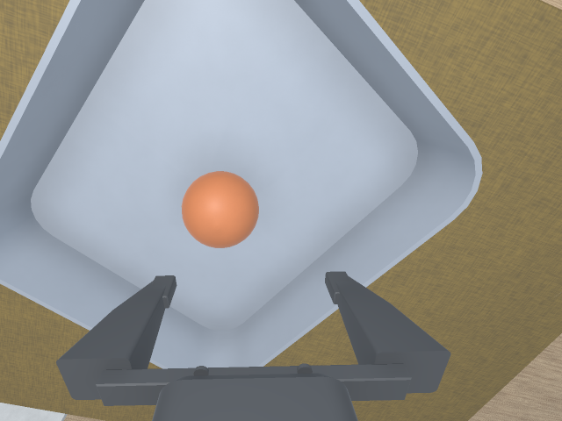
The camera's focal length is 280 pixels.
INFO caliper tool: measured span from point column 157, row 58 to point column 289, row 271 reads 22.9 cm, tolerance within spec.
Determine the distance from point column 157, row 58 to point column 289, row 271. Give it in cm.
22.9 cm
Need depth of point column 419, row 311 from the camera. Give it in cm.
34.6 cm
